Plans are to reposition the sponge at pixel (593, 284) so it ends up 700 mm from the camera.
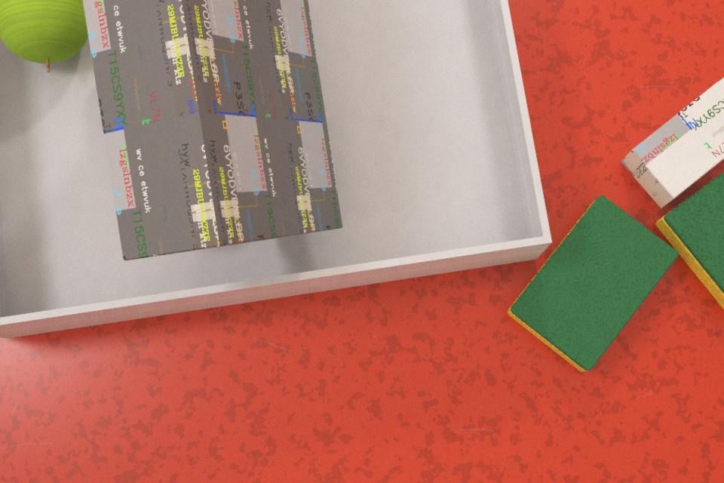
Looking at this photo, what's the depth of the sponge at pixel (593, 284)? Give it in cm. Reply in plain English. Approximately 68.5 cm.
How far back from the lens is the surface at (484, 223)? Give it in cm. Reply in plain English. Close to 71.7 cm.
